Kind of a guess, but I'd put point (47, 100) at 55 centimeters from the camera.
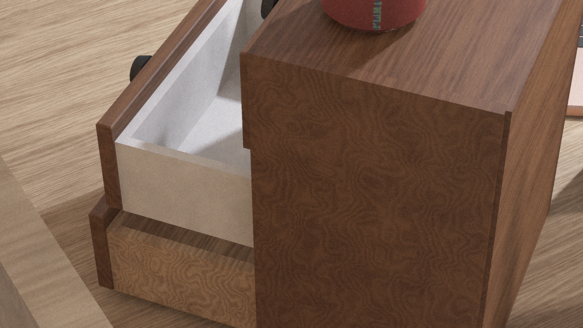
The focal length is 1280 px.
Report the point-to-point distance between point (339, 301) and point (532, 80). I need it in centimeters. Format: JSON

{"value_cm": 21}

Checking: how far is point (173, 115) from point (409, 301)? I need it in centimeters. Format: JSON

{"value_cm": 23}

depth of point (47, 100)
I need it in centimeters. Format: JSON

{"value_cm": 117}

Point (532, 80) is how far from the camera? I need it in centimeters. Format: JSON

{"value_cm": 76}

